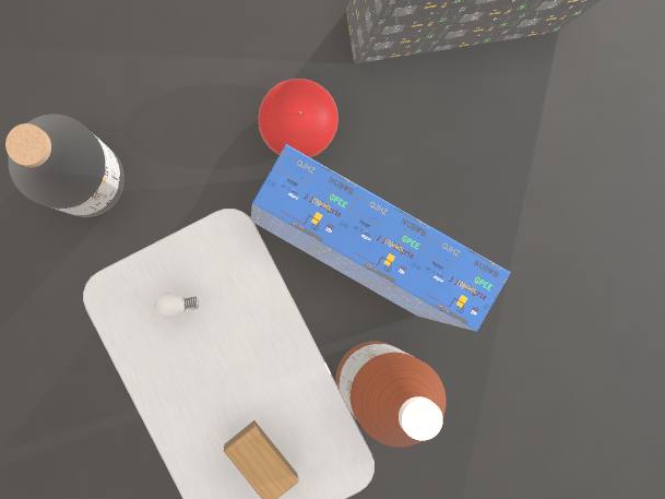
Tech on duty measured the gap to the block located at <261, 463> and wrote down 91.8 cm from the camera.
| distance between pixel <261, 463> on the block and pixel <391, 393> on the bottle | 12.4 cm |
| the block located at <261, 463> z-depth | 91.8 cm |
